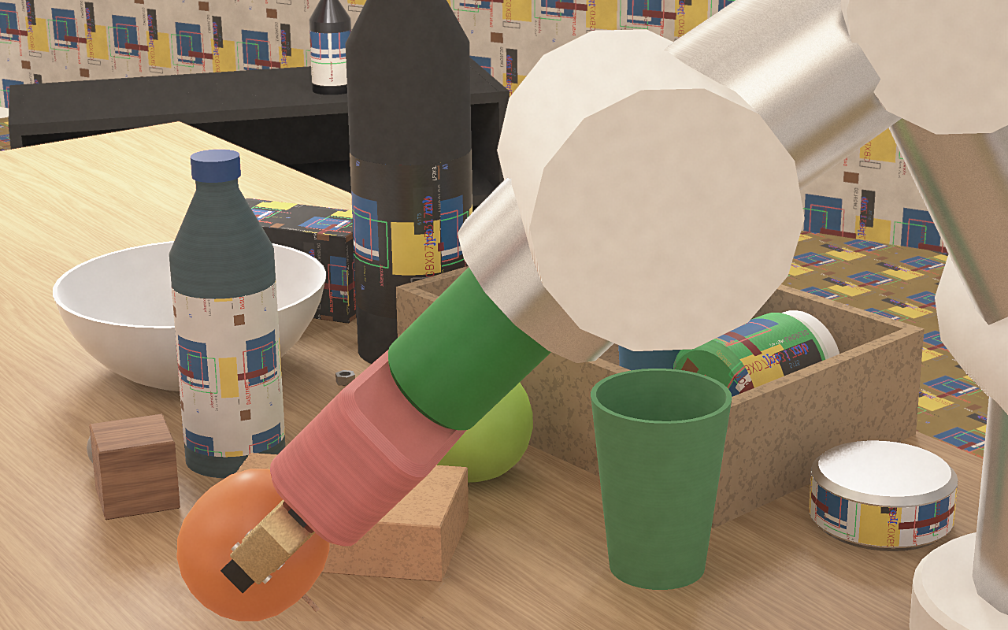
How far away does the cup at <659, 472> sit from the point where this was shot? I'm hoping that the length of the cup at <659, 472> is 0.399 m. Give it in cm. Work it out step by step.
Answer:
True span ≈ 12.3 cm
Endpoints: (631, 584), (665, 368)
Span in pixels = √((665 − 631)² + (584 − 368)²) = 219 px
Focal length ≈ 1740 px
Distance = focal length × true span / span in pixels = 1740 × 12.3 / 219 = 97.7 cm
